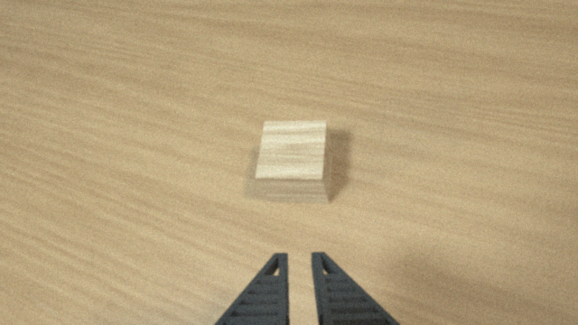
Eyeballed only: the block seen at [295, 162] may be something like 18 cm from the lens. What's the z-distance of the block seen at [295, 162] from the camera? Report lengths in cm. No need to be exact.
Estimated at 20 cm.

